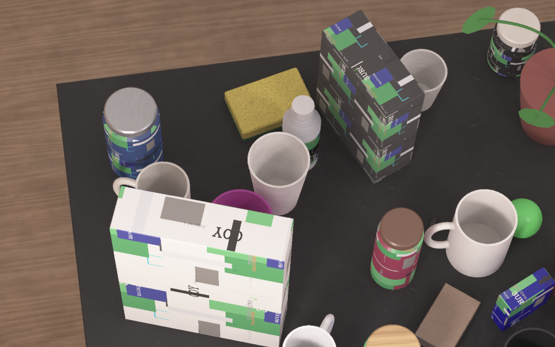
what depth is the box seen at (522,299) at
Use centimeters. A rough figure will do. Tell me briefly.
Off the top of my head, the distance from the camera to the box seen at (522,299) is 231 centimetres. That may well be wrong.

About 207 centimetres from the camera.

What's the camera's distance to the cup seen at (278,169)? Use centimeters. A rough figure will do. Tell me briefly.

It's about 221 centimetres away.

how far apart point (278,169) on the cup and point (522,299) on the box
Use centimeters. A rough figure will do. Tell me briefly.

roughly 38 centimetres

